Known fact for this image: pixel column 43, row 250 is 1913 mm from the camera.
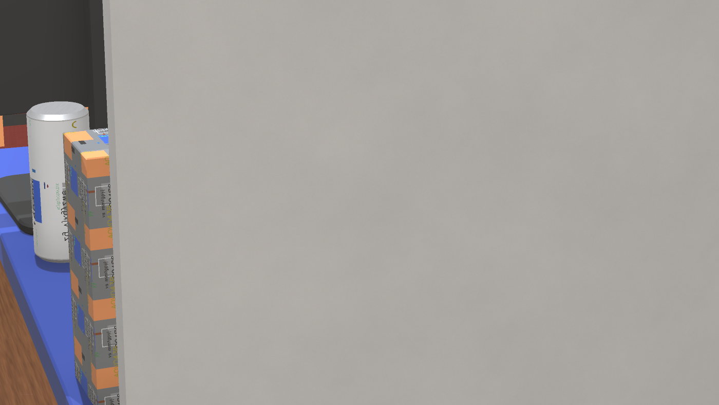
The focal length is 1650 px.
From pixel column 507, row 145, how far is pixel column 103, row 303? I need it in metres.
0.47 m

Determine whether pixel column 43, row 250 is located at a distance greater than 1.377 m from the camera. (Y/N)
Y

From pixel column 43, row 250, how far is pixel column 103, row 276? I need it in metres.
0.437 m

